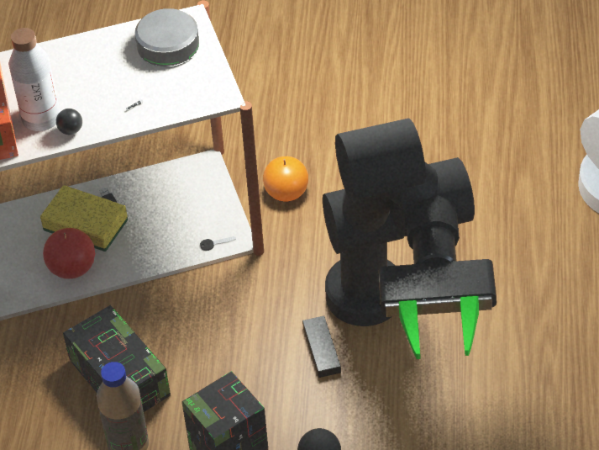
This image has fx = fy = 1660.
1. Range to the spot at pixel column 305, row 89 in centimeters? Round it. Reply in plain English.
It's about 263 cm away.
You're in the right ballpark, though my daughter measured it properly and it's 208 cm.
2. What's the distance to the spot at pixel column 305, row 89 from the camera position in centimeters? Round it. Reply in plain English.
208 cm, as you mentioned.
